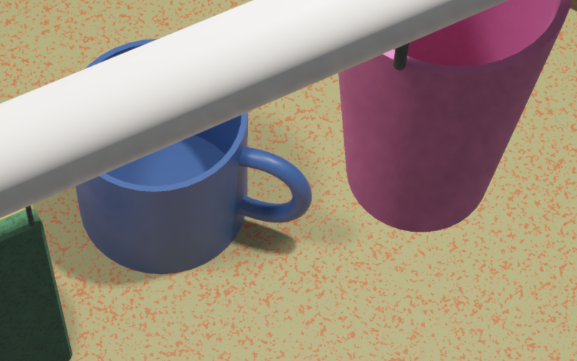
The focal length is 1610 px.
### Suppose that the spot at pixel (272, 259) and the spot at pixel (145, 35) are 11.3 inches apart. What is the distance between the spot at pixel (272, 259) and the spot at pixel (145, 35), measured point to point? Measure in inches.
11.3

